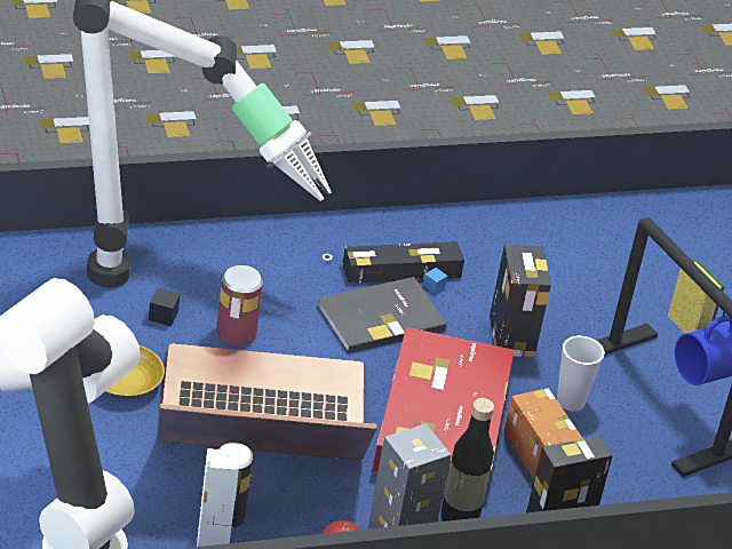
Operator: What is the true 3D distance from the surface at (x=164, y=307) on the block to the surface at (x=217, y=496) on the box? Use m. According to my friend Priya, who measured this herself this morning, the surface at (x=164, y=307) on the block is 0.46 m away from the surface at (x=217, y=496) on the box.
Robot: 0.46
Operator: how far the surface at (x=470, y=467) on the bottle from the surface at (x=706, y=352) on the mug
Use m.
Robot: 0.38
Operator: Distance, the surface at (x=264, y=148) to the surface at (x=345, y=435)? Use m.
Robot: 0.46
